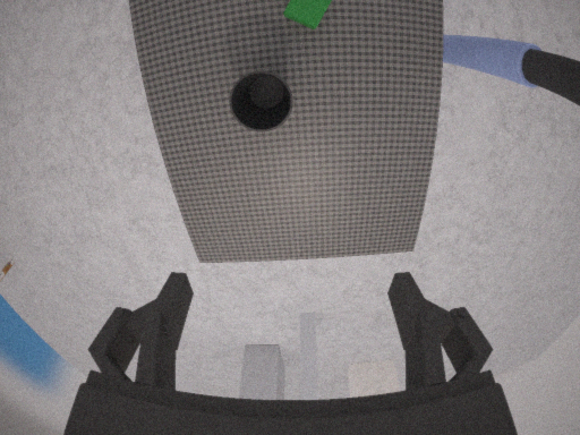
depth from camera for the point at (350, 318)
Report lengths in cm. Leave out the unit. 198.8
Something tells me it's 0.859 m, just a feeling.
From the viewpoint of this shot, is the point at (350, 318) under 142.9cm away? no
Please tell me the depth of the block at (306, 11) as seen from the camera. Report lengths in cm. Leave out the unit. 29.7
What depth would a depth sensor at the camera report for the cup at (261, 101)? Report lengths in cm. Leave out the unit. 41.7
